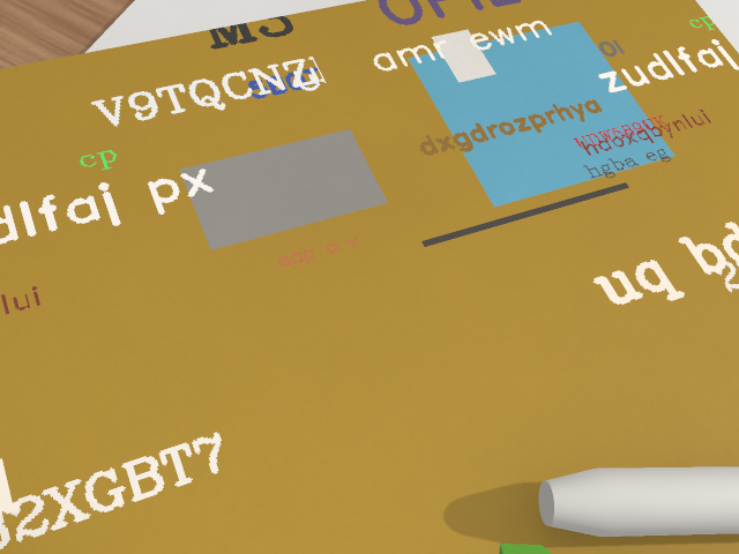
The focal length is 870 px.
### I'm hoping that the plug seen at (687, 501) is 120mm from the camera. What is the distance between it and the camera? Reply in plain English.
Measured from the camera, the plug seen at (687, 501) is 111mm away.

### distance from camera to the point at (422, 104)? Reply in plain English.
Along the camera's viewing axis, the point at (422, 104) is 150mm out.

